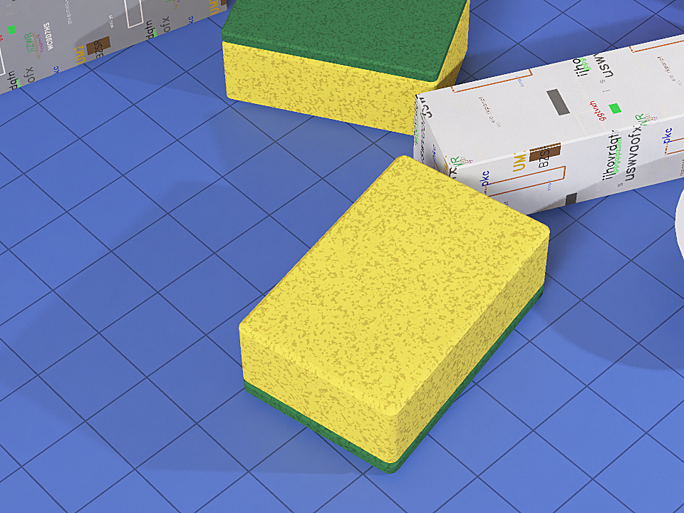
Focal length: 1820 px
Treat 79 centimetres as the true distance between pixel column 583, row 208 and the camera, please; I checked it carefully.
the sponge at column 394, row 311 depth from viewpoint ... 70 centimetres
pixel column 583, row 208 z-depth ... 79 centimetres
